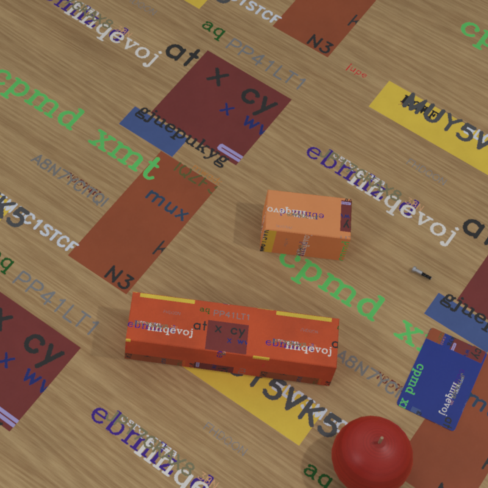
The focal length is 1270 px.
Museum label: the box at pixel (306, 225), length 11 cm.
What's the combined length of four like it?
44 cm.

